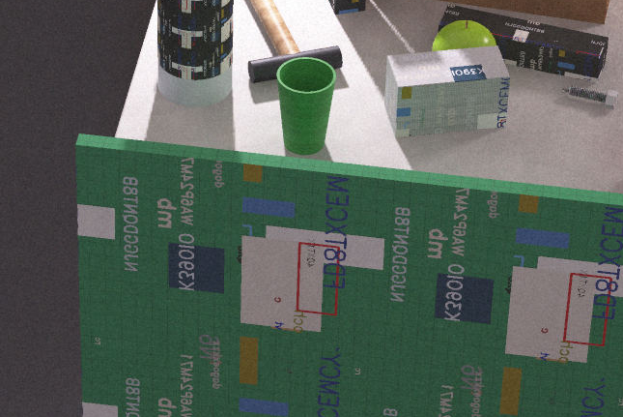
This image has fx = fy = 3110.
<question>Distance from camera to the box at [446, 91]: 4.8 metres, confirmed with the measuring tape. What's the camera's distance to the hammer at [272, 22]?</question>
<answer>5.01 metres</answer>
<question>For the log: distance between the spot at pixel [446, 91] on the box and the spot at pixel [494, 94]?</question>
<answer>0.08 metres</answer>
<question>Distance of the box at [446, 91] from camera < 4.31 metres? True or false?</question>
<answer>false</answer>
